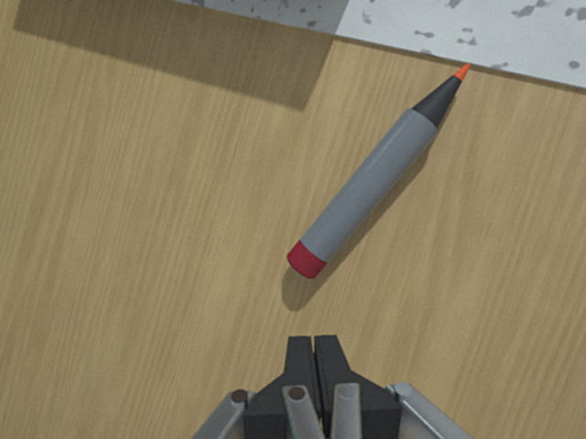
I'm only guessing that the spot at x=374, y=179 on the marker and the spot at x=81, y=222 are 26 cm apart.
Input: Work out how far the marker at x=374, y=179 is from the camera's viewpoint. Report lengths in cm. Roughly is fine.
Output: Along the camera's viewing axis, the marker at x=374, y=179 is 14 cm out.
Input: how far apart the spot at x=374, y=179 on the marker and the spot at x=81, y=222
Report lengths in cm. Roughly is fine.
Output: The segment joining the spot at x=374, y=179 on the marker and the spot at x=81, y=222 has a length of 17 cm.
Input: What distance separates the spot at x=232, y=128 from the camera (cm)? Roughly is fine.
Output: In camera coordinates, the spot at x=232, y=128 has a depth of 18 cm.
